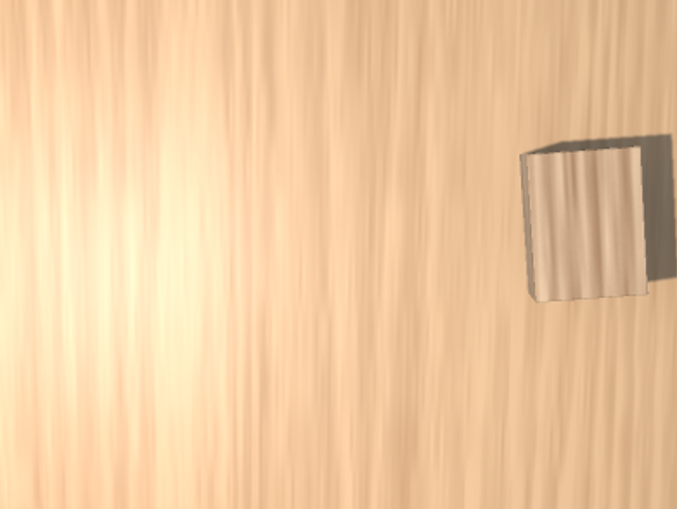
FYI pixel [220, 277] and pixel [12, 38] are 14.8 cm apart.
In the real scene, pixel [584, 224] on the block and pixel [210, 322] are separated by 18.6 cm, point to point.
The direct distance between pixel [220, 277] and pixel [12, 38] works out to 14.8 cm.
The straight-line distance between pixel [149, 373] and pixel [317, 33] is 18.3 cm.
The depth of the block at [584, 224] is 41.9 cm.
